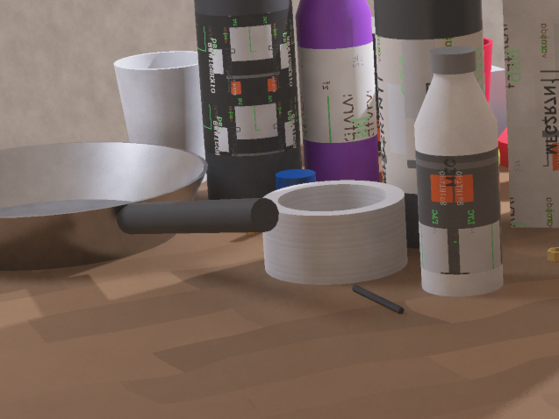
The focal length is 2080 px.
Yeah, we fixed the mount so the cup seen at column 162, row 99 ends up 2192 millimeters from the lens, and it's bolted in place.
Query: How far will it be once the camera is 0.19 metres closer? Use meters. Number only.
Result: 2.002
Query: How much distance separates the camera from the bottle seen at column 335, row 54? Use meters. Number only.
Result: 2.131
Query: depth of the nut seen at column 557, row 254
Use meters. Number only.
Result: 1.861
